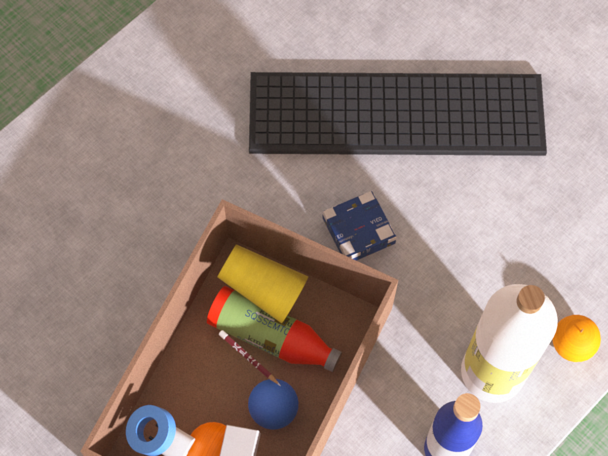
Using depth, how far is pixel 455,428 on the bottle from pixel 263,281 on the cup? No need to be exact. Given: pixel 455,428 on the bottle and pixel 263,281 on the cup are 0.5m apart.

0.5m.

